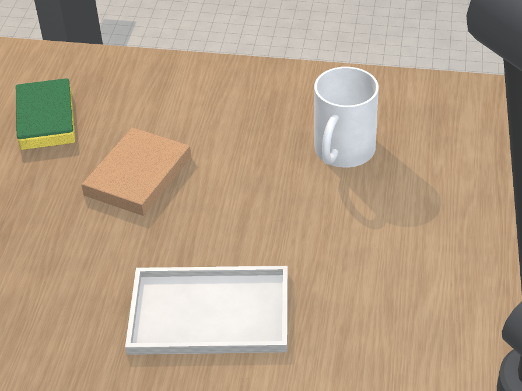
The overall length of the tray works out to 6.7 in.
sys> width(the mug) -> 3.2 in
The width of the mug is 3.2 in.
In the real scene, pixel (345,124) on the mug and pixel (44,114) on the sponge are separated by 16.5 in, point to point.
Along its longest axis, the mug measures 5.3 in.
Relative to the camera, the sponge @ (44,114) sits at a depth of 58.6 in.
